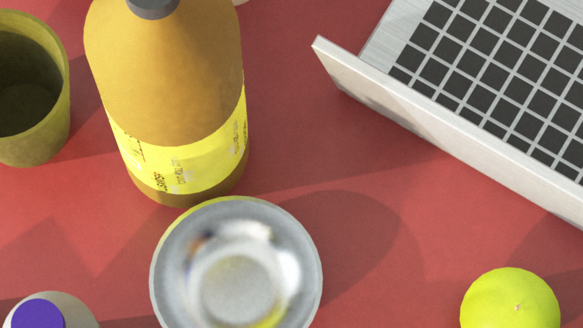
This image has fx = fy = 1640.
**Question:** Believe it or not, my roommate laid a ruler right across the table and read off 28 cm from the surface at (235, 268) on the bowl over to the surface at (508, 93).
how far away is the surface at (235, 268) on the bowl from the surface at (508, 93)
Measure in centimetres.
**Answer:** From what you told me, 28 cm.

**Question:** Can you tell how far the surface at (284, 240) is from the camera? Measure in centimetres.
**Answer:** 138 cm from the camera.

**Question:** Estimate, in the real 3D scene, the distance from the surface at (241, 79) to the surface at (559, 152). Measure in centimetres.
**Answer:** Straight line: 33 cm.

